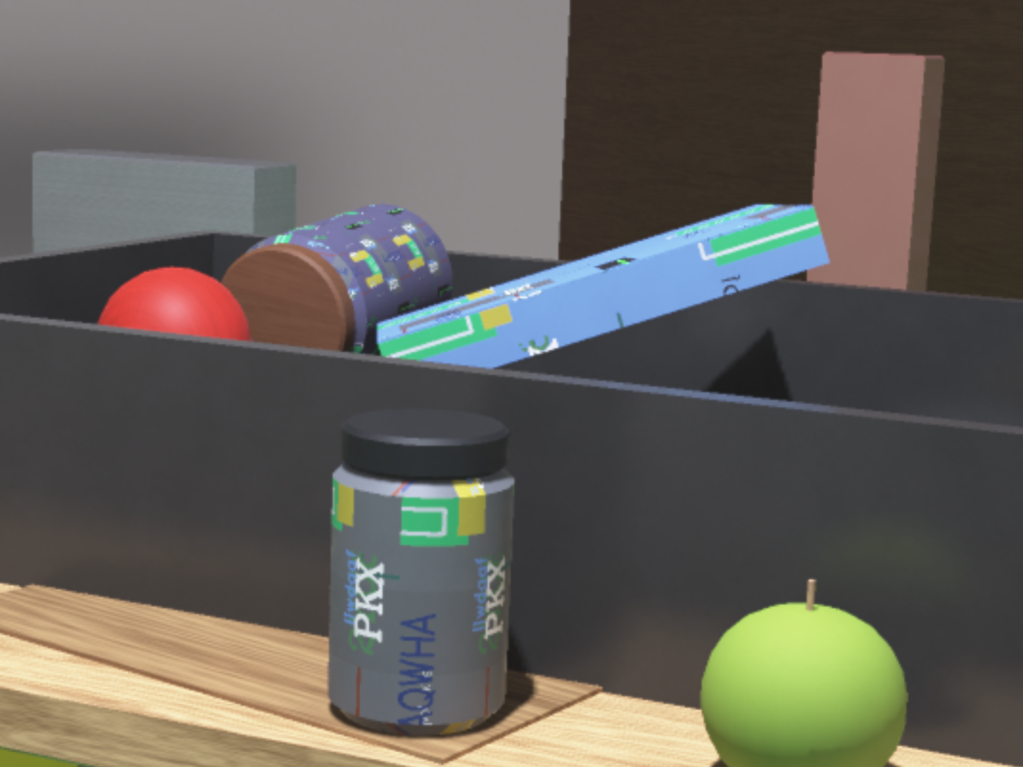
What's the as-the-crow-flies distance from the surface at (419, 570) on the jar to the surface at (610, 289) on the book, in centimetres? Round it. 26cm
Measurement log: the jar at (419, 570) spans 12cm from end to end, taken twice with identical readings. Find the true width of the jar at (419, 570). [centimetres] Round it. 7cm
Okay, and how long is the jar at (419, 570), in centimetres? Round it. 12cm
